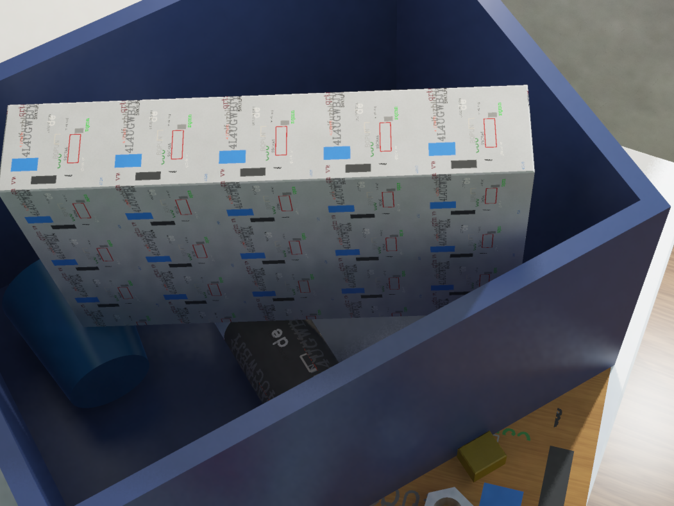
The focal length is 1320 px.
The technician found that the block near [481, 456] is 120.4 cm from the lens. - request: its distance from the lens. 120.4 cm.
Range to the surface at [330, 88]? 135.5 cm.
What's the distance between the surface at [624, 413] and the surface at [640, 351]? 12.9 cm.
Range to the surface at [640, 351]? 243.9 cm.
